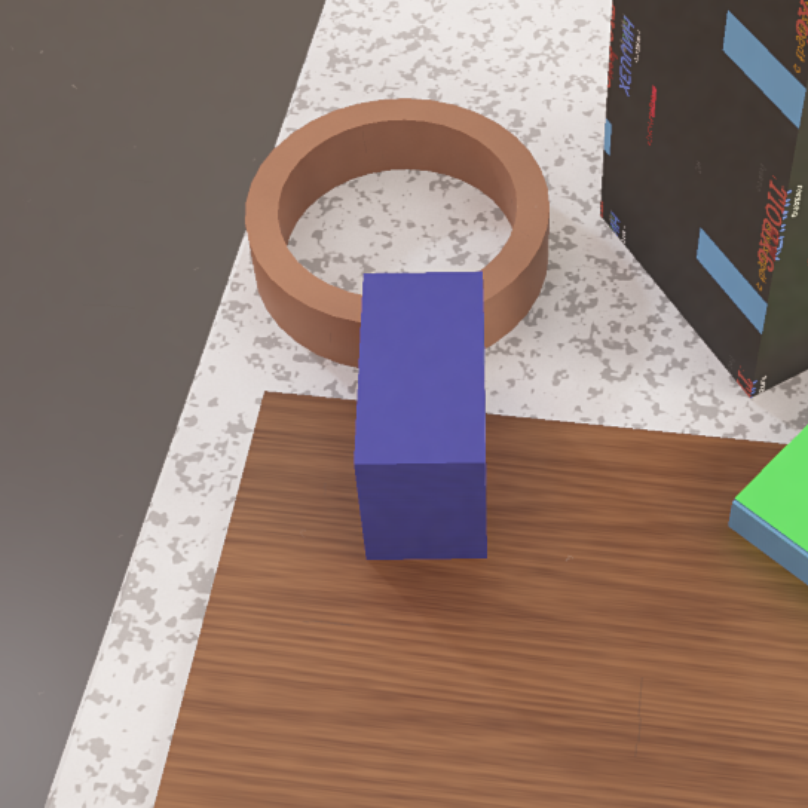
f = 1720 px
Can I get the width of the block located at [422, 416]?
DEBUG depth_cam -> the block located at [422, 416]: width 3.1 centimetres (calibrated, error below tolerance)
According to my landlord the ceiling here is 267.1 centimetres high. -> 3.1 centimetres
